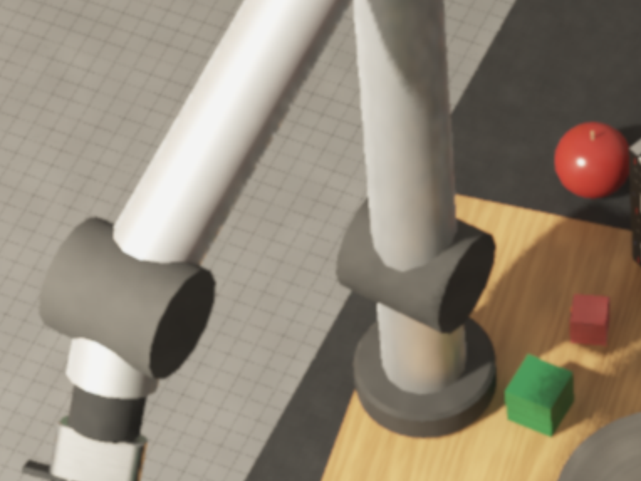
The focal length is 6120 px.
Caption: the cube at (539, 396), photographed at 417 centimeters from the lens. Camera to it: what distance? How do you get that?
Depth ≈ 417.0 cm, as given
So the depth is 417.0 cm.
